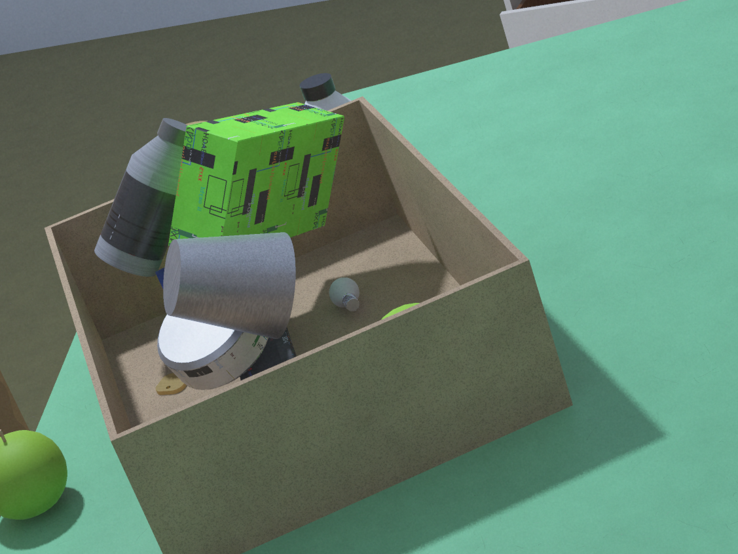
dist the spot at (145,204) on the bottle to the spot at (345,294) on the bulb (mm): 179
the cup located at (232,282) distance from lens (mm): 1162
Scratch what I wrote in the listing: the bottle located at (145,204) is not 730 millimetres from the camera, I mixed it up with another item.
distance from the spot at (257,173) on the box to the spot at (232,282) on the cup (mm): 137
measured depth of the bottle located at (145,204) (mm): 1330
